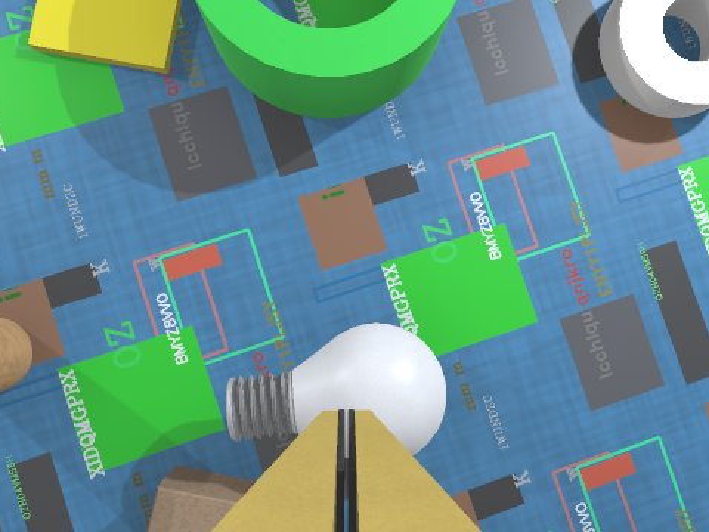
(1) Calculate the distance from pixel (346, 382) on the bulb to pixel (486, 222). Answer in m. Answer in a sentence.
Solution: It's about 0.109 m.
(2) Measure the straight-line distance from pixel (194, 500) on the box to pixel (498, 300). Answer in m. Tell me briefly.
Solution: 0.158 m or so.
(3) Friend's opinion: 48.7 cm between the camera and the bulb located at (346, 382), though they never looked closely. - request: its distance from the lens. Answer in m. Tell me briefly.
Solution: Maybe 0.196 m.
